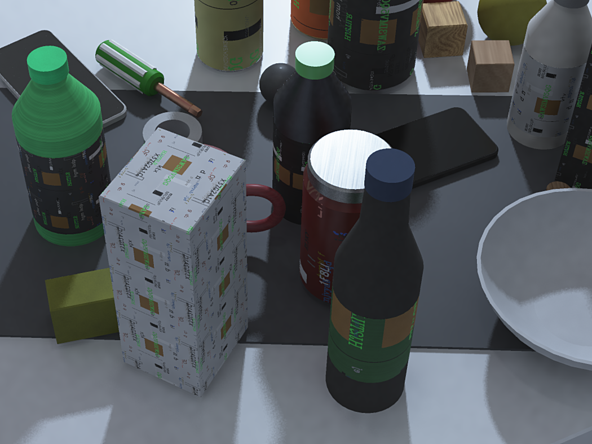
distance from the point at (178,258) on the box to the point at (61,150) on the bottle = 7.2 in
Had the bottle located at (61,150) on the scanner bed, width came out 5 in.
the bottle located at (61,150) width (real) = 5 in
